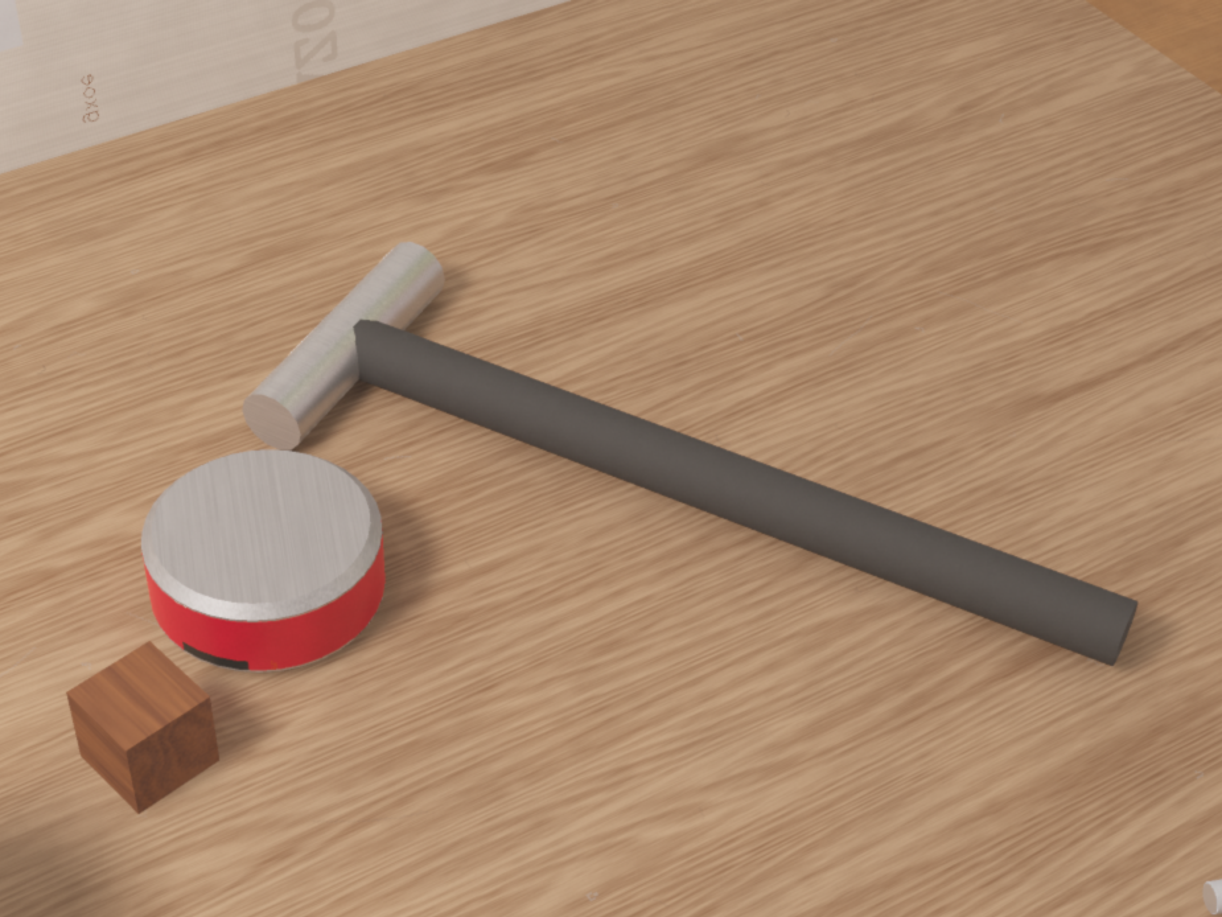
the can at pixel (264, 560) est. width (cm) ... 8
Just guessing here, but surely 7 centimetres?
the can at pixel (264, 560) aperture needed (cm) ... 8
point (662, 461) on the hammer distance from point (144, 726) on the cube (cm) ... 22
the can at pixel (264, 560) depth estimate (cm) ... 72
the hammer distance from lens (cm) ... 78
